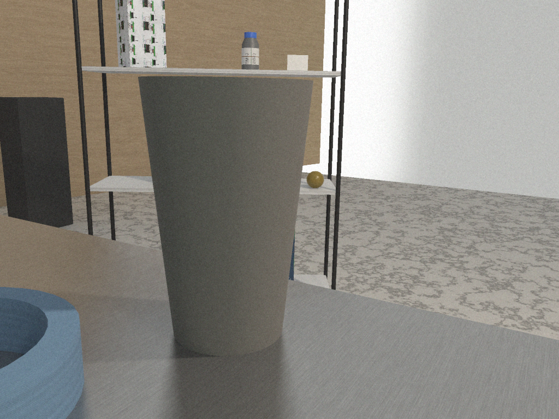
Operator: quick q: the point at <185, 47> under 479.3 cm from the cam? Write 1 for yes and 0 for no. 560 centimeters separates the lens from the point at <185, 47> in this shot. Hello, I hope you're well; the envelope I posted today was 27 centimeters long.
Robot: 0
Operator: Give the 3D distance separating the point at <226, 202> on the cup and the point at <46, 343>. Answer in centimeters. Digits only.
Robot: 10.2
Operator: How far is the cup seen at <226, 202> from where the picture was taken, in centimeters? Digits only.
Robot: 24.8
